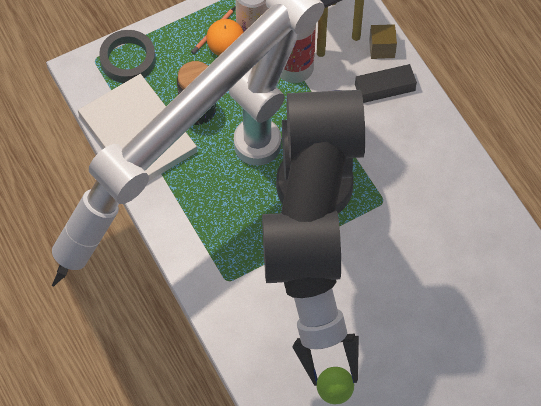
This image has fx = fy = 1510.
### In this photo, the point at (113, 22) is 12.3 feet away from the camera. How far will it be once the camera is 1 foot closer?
11.3 feet

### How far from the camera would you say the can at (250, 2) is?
8.9 feet

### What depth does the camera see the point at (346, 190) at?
8.6 feet

